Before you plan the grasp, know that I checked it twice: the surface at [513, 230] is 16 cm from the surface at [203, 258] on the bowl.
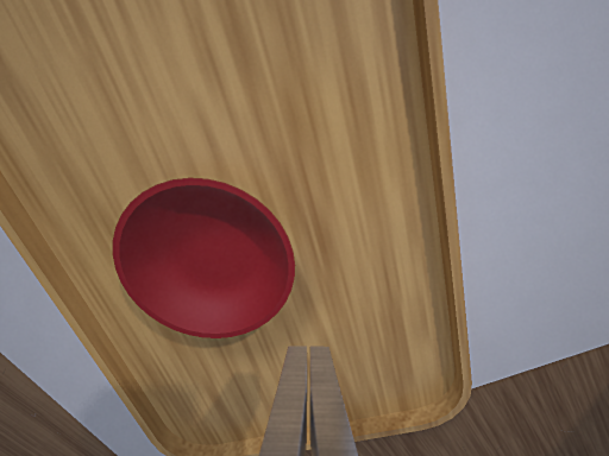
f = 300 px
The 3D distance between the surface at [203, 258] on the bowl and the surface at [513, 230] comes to 16 cm.
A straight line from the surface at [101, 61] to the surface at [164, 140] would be 4 cm long.
